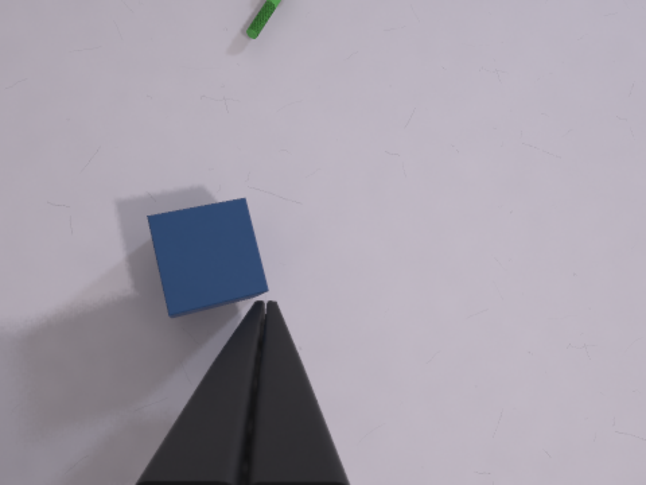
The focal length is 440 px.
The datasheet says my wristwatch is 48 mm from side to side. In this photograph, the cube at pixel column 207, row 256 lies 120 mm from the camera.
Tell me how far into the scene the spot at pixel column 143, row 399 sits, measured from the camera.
The depth is 133 mm.
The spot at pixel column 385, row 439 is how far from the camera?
The camera is 154 mm from the spot at pixel column 385, row 439.
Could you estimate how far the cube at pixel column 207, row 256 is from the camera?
From what you told me, 120 mm.
